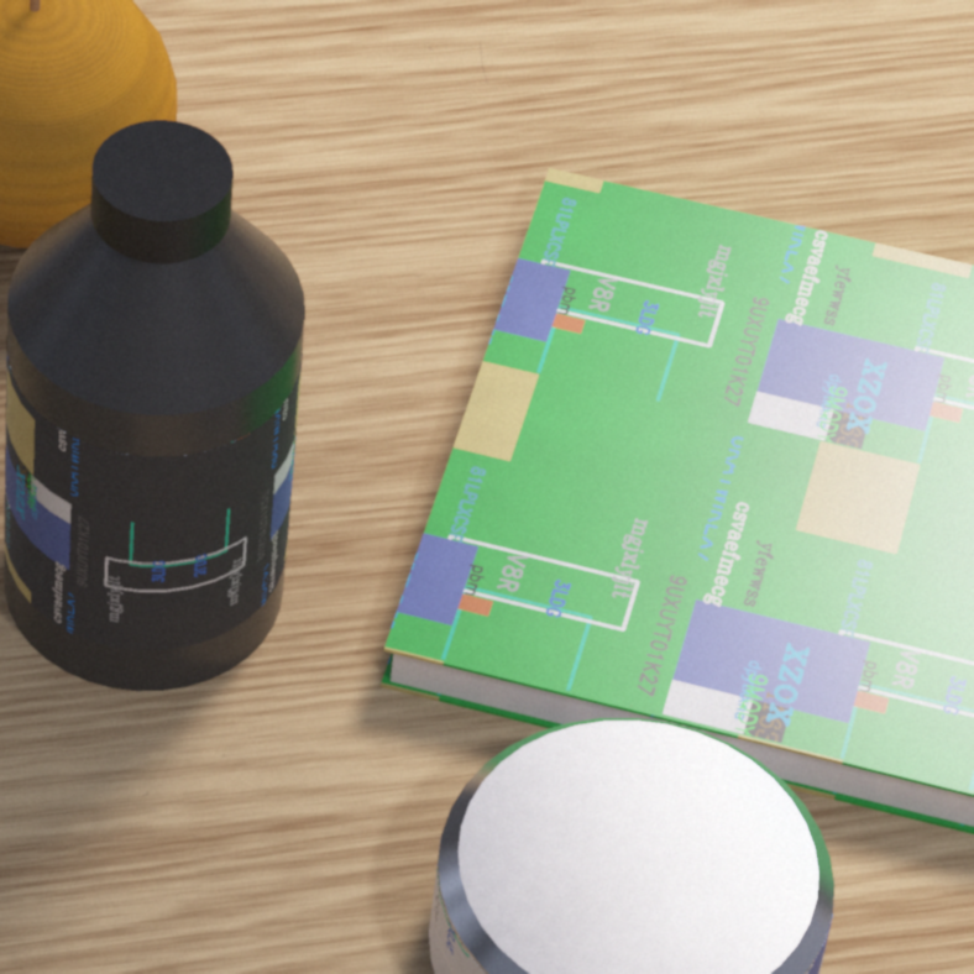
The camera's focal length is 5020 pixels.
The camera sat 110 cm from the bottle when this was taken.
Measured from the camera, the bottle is 110 cm away.
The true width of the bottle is 6.5 cm.
